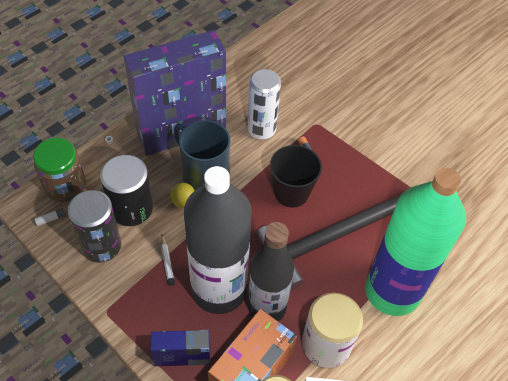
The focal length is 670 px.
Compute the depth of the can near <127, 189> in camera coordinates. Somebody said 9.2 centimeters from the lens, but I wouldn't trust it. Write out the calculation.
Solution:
Actual span ≈ 6.8 cm
Edge pixels: (107, 195), (149, 185)
Span in pixels = √((149 − 107)² + (195 − 185)²) = 43 px
Distance from the camera = focal length × actual span ÷ span in pixels = 670 × 6.8 ÷ 43 = 106.0 cm
